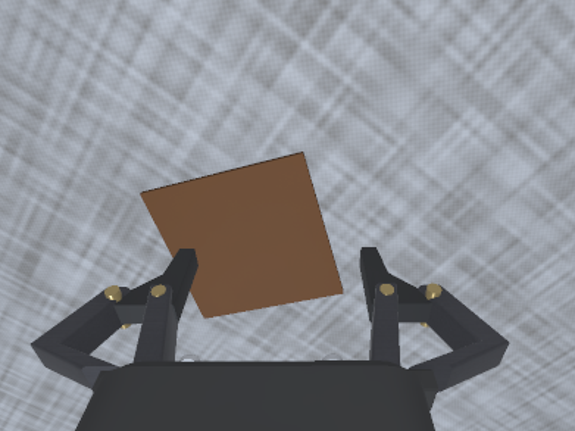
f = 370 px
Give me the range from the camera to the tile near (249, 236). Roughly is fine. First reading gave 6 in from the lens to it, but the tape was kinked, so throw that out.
It's 7 in away.

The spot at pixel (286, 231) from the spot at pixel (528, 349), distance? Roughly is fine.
Close to 6 in.

